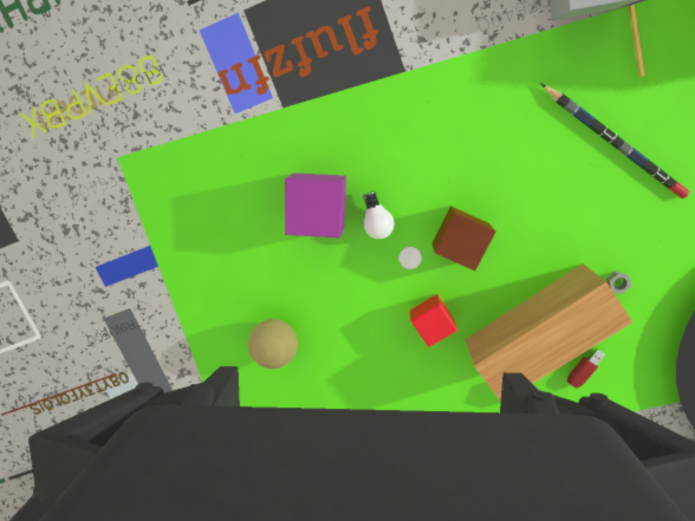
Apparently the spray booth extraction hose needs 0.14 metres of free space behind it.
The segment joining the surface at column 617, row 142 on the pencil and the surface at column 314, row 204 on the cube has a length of 0.24 metres.
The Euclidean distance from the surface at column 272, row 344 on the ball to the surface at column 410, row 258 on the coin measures 0.14 metres.
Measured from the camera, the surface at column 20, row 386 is 0.55 metres away.
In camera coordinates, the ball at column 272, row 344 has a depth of 0.48 metres.
